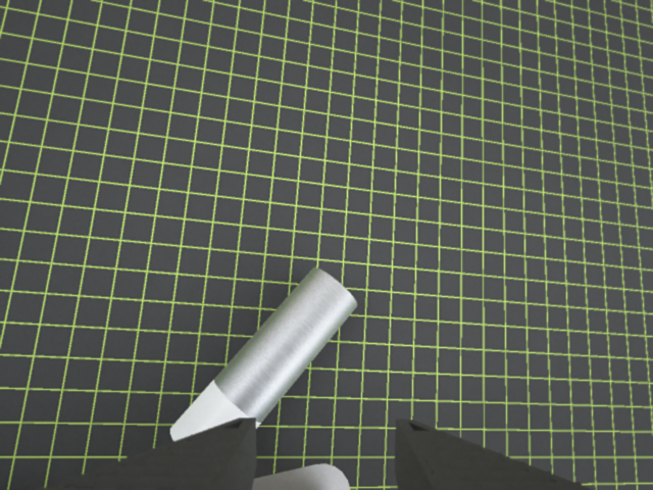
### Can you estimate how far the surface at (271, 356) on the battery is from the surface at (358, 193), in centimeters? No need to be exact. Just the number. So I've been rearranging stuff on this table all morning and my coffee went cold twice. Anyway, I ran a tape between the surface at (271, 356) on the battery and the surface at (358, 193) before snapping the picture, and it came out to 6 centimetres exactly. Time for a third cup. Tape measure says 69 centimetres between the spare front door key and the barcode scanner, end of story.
6

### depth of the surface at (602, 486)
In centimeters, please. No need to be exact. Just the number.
13

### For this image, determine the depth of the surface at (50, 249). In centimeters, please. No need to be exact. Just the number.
11

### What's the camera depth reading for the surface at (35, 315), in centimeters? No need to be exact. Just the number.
11

